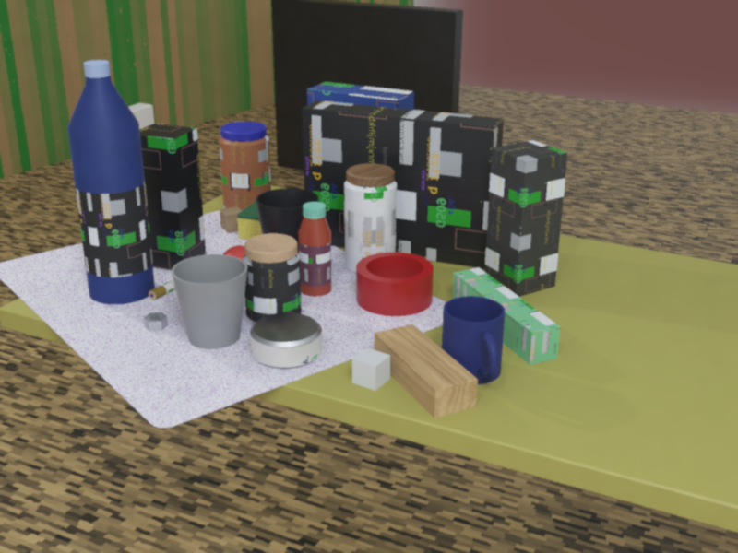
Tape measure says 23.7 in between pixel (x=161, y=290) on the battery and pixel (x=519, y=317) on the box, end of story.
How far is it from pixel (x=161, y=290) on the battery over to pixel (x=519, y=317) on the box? 23.7 in
